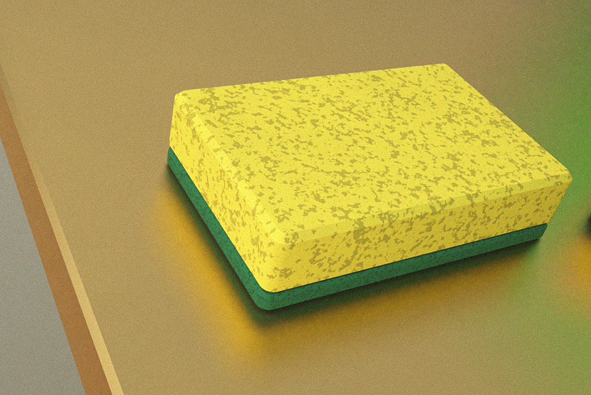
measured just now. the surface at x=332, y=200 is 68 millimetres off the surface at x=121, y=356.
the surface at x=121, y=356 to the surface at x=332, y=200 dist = 68 millimetres
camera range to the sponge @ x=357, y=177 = 222 millimetres
